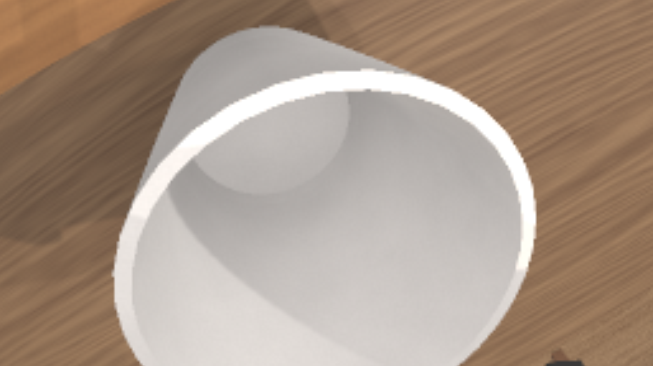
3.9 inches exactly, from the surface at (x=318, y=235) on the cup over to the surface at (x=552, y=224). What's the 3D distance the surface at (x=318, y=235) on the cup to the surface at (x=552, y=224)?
3.9 inches.
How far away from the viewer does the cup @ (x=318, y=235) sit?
Approx. 5.6 inches.
